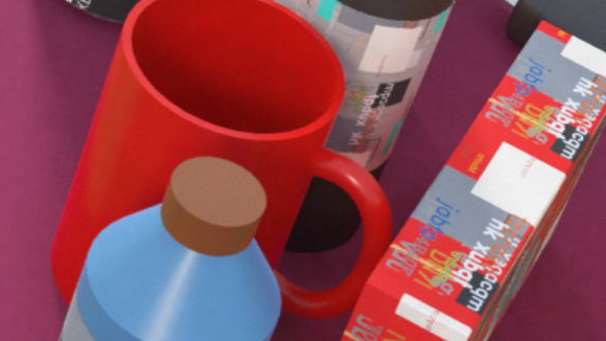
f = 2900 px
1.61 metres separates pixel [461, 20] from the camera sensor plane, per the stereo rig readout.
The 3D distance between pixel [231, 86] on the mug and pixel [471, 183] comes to 0.13 metres.
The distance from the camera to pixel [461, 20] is 1.61 metres.
